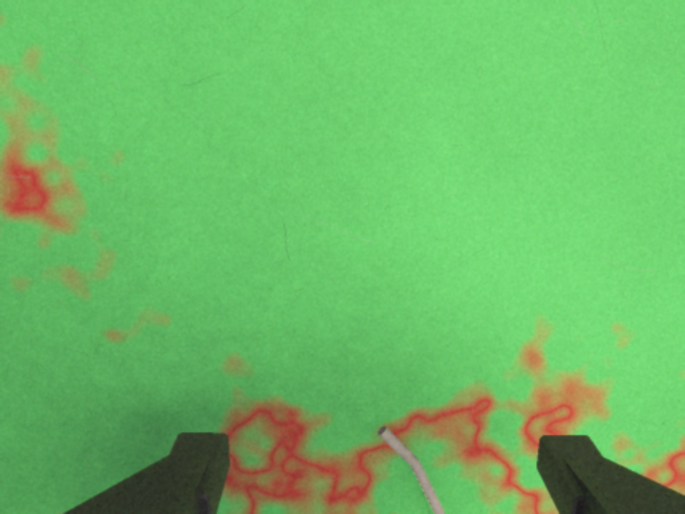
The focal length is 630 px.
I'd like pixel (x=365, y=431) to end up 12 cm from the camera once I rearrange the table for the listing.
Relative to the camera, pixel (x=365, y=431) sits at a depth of 17.7 cm.
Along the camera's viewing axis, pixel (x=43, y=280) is 15.8 cm out.
